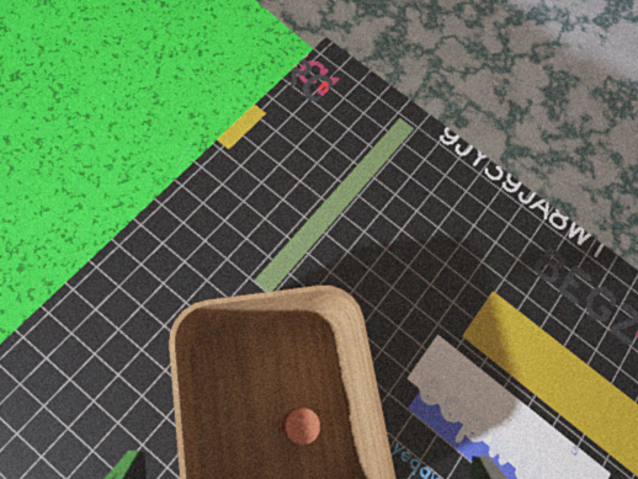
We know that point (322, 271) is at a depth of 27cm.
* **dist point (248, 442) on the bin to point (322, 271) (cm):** 9.8
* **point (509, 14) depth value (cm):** 103.8
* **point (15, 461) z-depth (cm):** 21.4
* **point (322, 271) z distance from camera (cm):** 27
